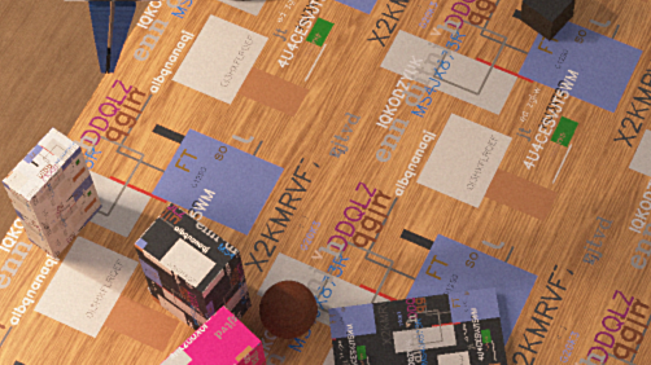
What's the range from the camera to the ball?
~2.15 meters

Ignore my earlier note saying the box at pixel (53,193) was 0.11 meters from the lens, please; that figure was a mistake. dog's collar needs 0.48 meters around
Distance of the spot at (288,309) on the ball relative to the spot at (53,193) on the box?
~0.29 meters

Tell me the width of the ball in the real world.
~0.06 meters

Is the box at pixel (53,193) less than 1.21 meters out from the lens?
no

